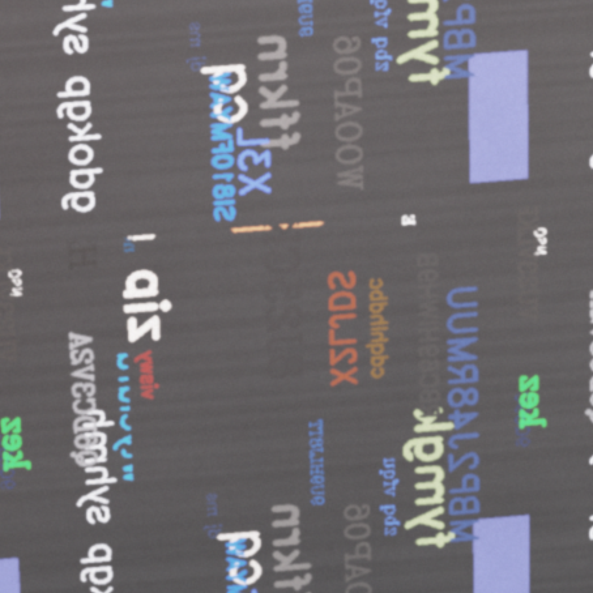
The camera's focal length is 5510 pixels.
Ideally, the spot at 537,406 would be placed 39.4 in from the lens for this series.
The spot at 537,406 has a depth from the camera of 37.2 in.
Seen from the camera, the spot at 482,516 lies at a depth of 37.5 in.
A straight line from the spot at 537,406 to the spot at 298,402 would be 1.6 in long.
